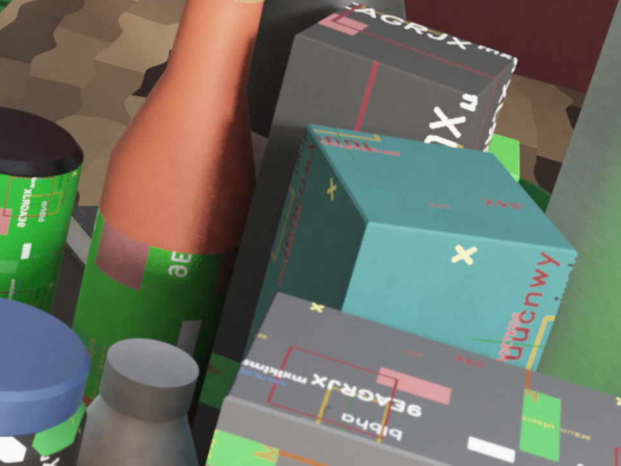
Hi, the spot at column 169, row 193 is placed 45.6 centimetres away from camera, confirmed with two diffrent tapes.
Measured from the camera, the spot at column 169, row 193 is 45.6 centimetres away.
